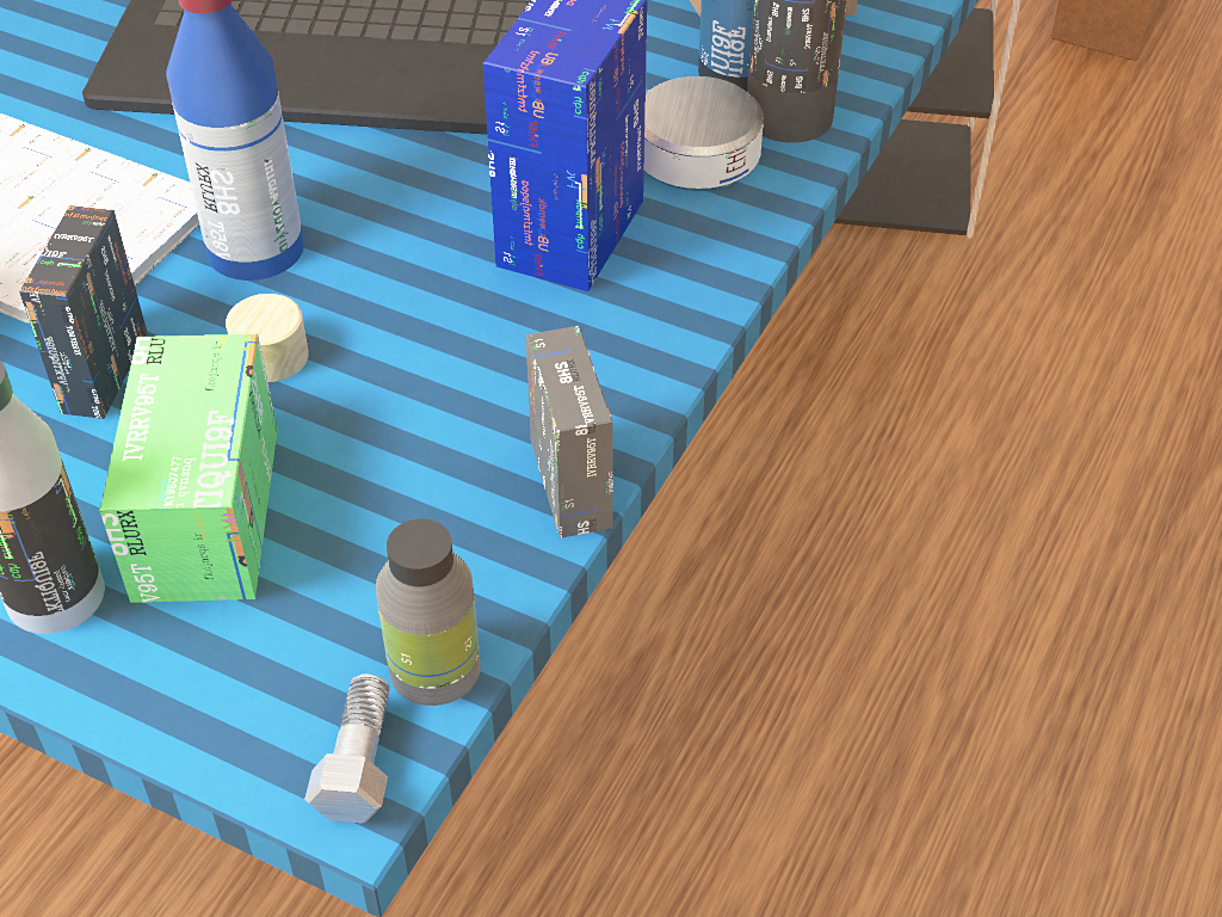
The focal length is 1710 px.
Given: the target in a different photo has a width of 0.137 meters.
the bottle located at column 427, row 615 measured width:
0.044 meters
